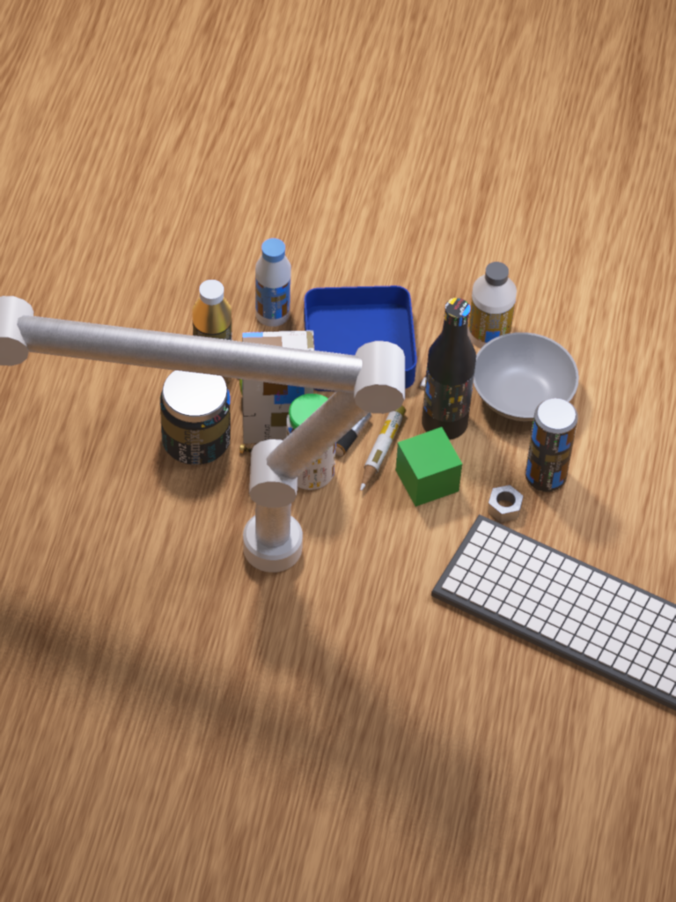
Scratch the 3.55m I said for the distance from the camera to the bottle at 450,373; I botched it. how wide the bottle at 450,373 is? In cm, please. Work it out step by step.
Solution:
Depth ~ 303.2 cm
Edges: (427, 366), (473, 371)
Apparent size = sqrt((473 - 427)**2 + (371 - 366)**2) = 46 px
Focal length ~ 2470 px
Real size = depth * apparent size / focal length = 303.2 * 46 / 2470 = 5.6 cm
